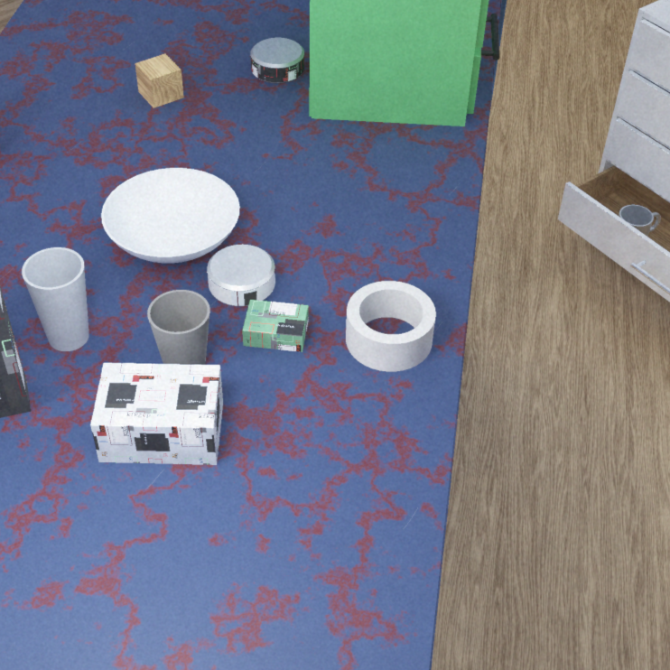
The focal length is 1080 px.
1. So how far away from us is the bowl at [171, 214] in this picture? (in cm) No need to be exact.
146 cm
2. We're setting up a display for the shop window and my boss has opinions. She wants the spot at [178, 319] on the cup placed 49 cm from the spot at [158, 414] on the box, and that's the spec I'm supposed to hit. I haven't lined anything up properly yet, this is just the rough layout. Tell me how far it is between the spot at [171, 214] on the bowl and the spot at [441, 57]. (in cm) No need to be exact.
44 cm
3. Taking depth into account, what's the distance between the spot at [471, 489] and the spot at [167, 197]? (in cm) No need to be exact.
106 cm
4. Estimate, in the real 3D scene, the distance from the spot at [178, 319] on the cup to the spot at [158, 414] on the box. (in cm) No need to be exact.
16 cm
